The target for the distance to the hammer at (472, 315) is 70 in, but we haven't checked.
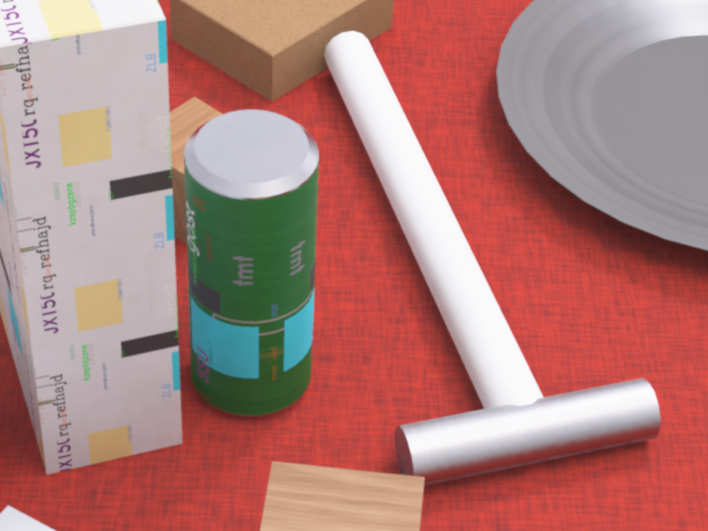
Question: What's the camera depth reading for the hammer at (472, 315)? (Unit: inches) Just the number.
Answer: 31.6

